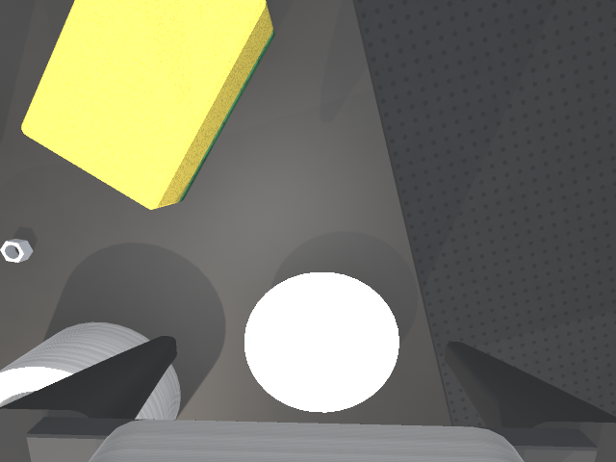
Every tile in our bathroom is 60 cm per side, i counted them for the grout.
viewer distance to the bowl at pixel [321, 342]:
20.7 cm
